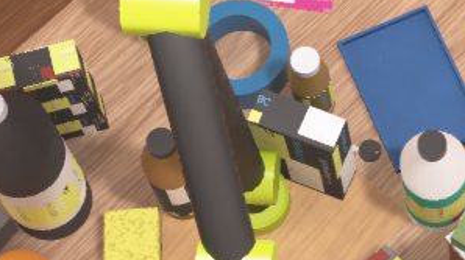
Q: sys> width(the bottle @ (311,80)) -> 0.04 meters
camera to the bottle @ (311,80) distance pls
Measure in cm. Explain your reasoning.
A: Physical size: about 4.0 cm (from the question)
Opposite edges: (291, 85), (329, 77)
Size in the image = sqrt((329 - 291)^2 + (85 - 77)^2) = 39 px
Focal length: about 2110 px
Distance from the camera = focal length * physical size / size in the image = 2110 * 4.0 / 39 = 216.4 cm
